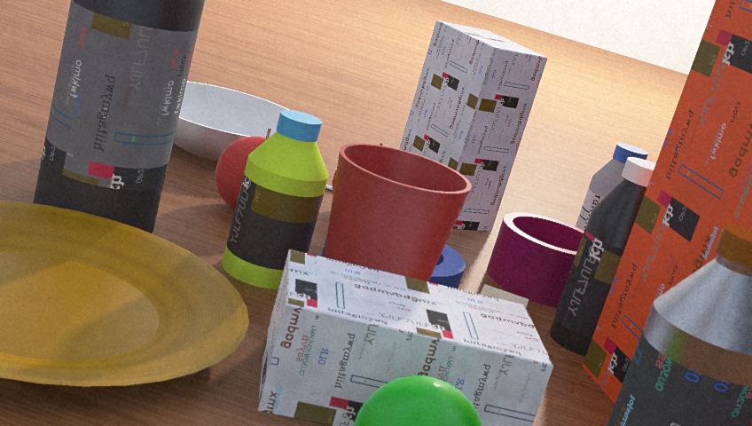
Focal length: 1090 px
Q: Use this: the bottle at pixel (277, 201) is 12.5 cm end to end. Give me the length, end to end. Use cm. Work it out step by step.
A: Real size = 12.5 cm (given)
No estimate is needed, so the answer is 12.5 cm.
